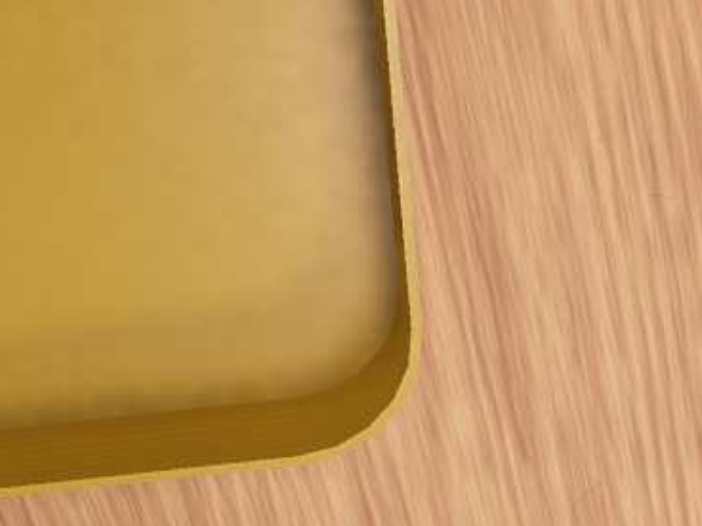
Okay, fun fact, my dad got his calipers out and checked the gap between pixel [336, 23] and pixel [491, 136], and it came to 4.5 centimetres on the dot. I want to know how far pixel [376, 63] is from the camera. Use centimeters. Approximately 26.8 centimetres.
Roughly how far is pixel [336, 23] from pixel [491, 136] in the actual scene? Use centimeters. 4.5 centimetres.
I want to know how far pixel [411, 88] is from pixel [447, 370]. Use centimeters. Approximately 7.2 centimetres.
